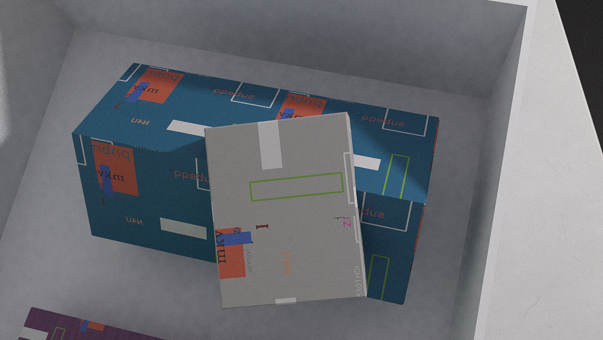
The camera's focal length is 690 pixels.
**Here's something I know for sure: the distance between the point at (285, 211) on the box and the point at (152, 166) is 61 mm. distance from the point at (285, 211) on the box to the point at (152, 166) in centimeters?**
6.1 centimetres

